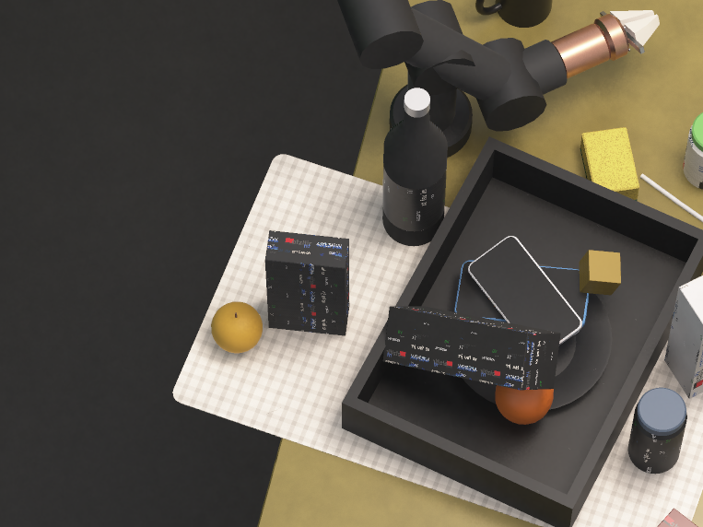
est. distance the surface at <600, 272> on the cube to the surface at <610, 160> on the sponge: 19 centimeters.
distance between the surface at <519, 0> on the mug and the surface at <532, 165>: 24 centimeters.
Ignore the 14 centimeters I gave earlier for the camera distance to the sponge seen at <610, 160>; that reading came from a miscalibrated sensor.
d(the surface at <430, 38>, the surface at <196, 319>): 111 centimeters.
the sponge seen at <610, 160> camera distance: 411 centimeters.
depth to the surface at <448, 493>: 395 centimeters.
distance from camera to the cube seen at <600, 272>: 398 centimeters.
